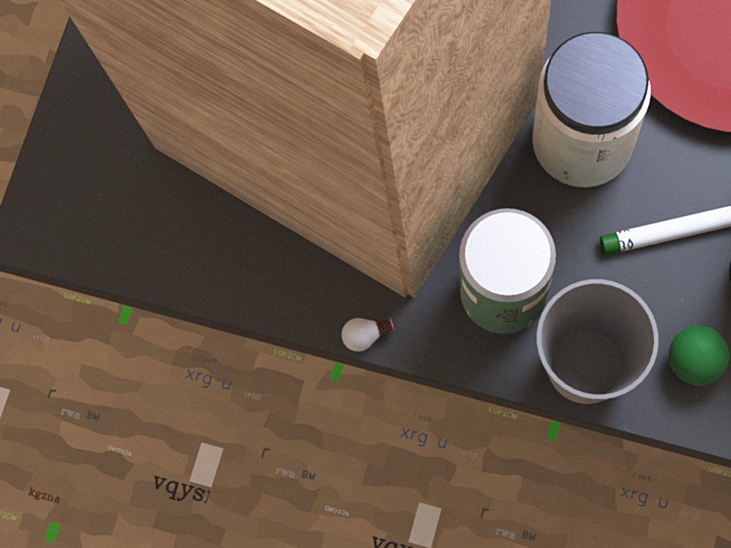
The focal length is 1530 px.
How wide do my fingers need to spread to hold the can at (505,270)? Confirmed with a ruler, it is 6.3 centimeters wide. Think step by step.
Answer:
Actual size: about 6.3 cm (from the question)
So the width is 6.3 cm.
